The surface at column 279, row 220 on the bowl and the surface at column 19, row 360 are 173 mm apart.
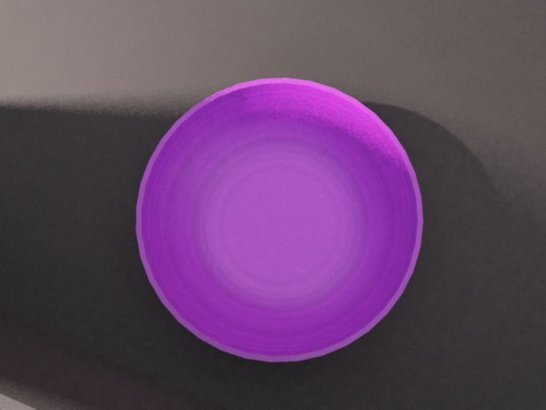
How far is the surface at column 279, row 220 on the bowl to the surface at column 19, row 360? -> 173 mm
